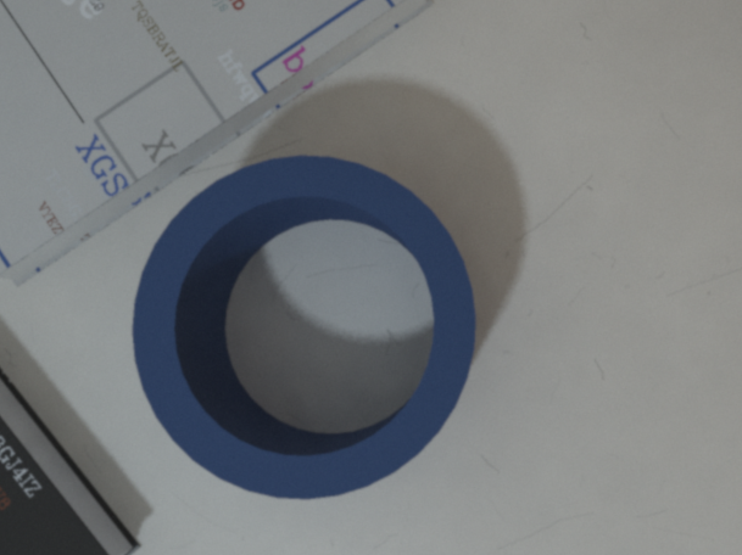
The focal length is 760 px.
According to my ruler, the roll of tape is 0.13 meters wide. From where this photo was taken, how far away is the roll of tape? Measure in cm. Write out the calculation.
True size ≈ 13.0 cm, as given
Edge pixels: (181, 449), (425, 205)
Apparent size = √((425 - 181)² + (449 - 205)²) = 345 px
Depth = focal length × true size / apparent size = 760 × 13.0 / 345 = 28.6 cm
